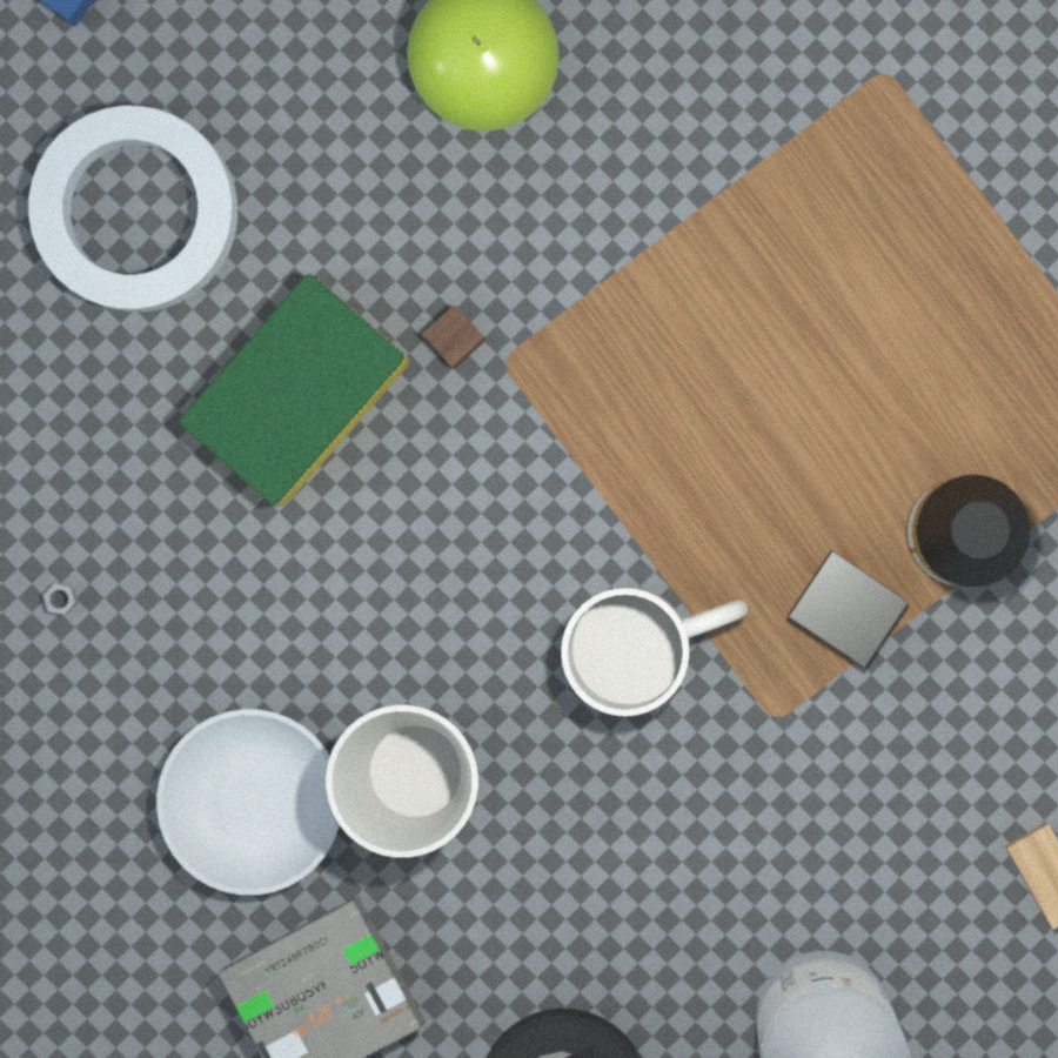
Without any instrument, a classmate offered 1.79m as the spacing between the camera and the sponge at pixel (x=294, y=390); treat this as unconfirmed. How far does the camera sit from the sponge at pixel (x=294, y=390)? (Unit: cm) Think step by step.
Real size ~ 7.5 cm
Opposite edges: (244, 346), (345, 436)
Apparent size = sqrt((345 - 244)**2 + (436 - 346)**2) = 135 px
Focal length ~ 3190 px
Depth = focal length * real size / apparent size = 3190 * 7.5 / 135 = 177.2 cm
